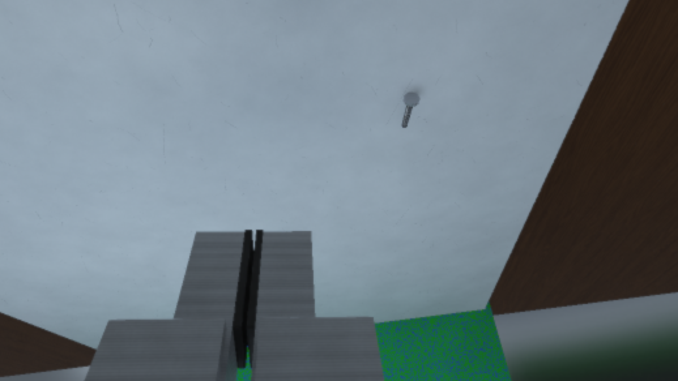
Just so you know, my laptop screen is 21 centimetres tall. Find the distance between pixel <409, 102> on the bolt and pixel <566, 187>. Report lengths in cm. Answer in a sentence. Going straight from pixel <409, 102> on the bolt to pixel <566, 187> covers 240.5cm.
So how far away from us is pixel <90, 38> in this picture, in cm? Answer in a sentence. Measured from the camera, pixel <90, 38> is 28cm away.
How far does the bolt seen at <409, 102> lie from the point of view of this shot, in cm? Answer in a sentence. Seen from the camera, the bolt seen at <409, 102> lies at a depth of 35cm.
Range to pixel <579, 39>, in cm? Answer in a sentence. The distance from the camera to pixel <579, 39> is 33.1cm.
